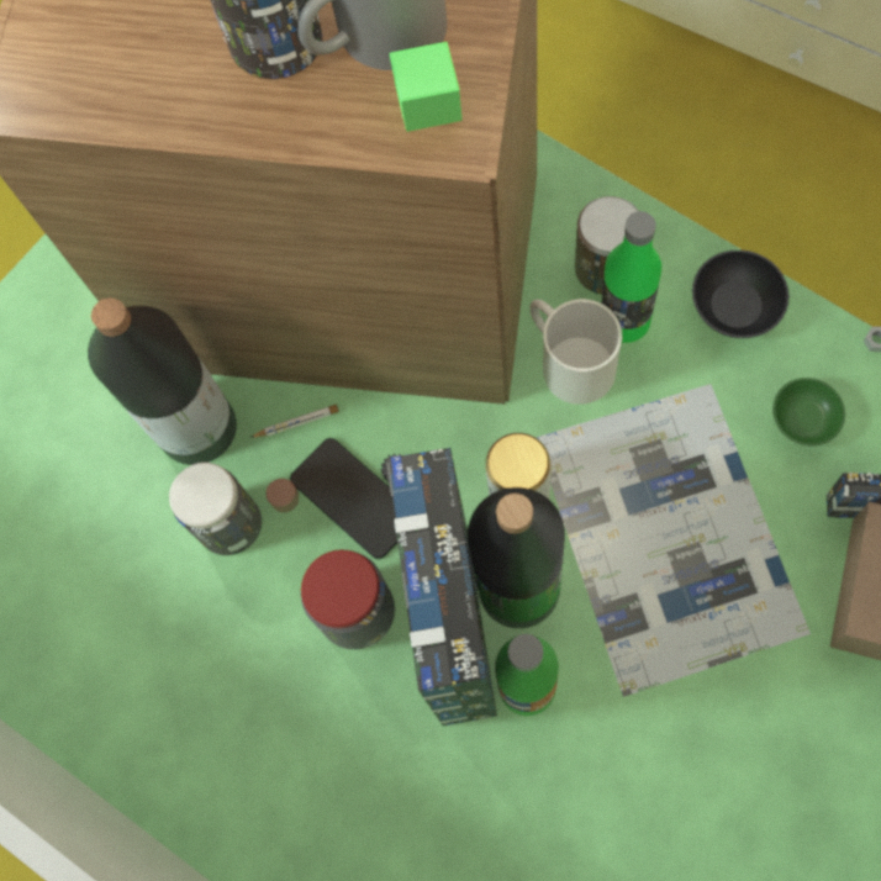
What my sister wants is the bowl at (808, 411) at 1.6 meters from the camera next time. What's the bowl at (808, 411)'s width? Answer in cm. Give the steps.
Distance ~ 140.0 cm
Edge pixels: (773, 412), (844, 412)
Apparent size = 844 - 773 = 71 px
Focal length ~ 1250 px
True size = distance * apparent size / focal length = 140.0 * 71 / 1250 = 8.0 cm
